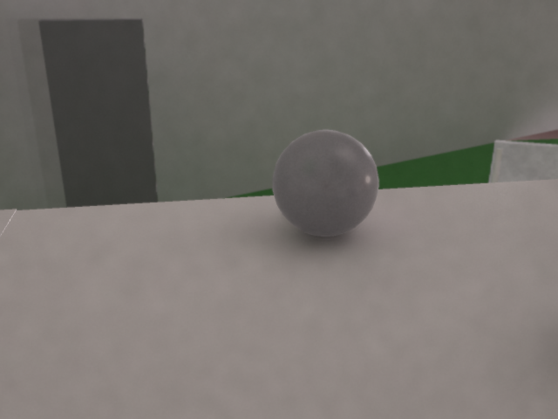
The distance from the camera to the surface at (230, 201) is 27.8cm.
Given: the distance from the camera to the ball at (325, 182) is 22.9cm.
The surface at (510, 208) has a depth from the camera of 28.5cm.
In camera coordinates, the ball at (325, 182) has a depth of 22.9cm.
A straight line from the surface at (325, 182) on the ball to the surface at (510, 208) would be 10.9cm long.
